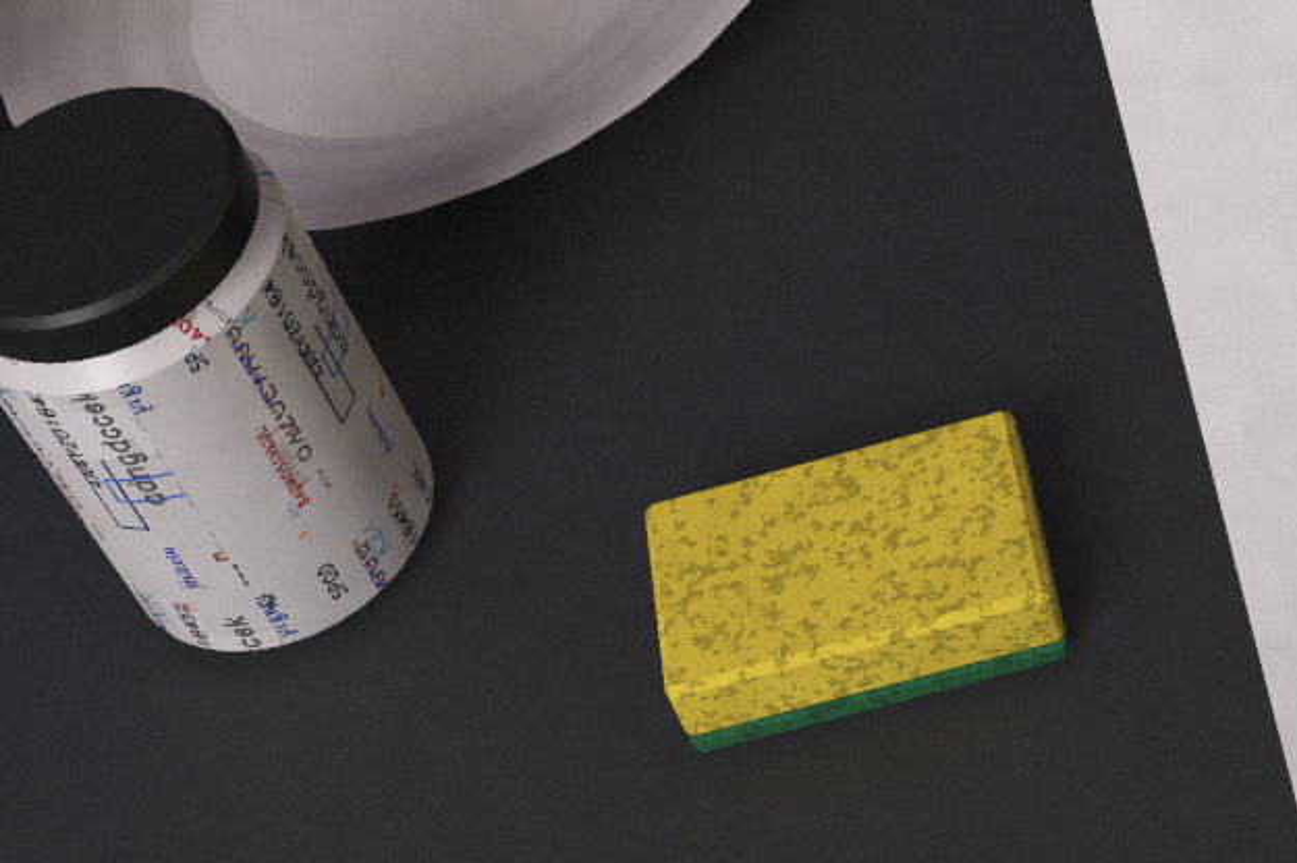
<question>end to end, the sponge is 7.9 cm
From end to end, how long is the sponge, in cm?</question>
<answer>7.9</answer>
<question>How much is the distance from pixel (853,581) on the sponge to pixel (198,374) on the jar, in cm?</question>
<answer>13.4</answer>
